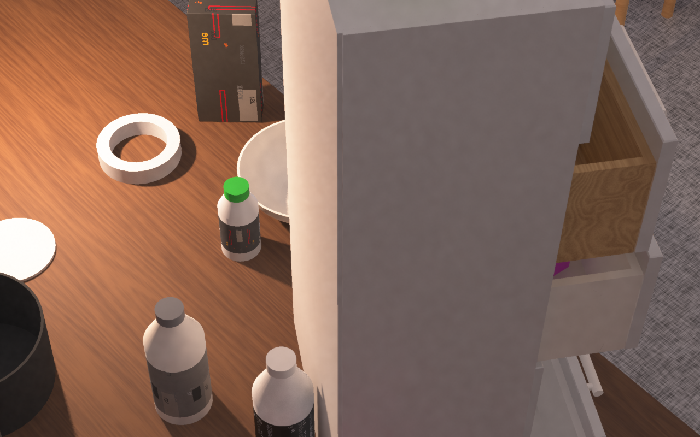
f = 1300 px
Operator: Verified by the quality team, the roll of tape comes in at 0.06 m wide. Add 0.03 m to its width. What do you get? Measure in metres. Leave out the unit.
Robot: 0.09
